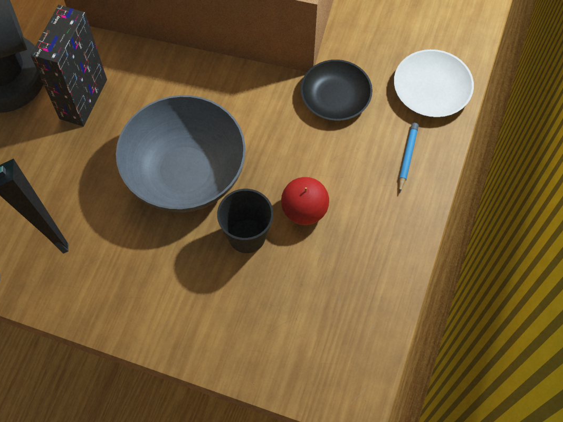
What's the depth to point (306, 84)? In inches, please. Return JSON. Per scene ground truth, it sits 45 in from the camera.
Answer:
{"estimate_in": 45}
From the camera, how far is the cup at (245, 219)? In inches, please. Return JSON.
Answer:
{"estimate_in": 42.1}
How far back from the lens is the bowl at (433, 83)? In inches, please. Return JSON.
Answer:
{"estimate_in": 45.5}
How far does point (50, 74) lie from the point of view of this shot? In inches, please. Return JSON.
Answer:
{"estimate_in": 40.4}
